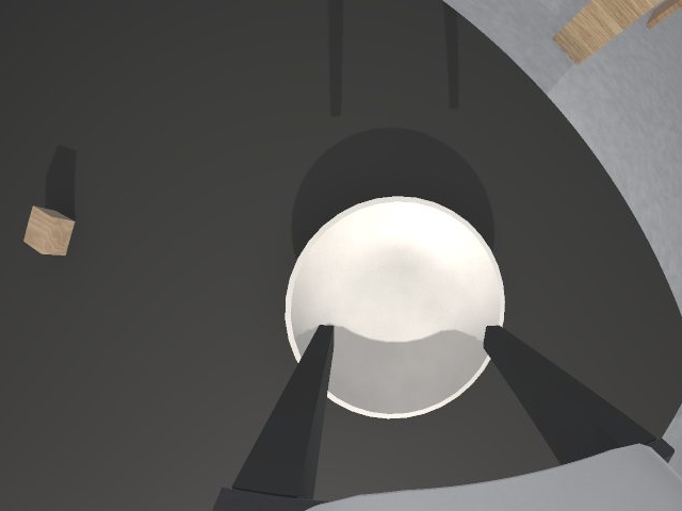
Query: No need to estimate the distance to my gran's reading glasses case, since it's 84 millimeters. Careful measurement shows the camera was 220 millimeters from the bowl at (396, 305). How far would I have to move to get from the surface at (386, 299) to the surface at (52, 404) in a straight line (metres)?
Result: 0.339 meters.
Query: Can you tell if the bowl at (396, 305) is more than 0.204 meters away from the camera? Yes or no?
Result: Yes.
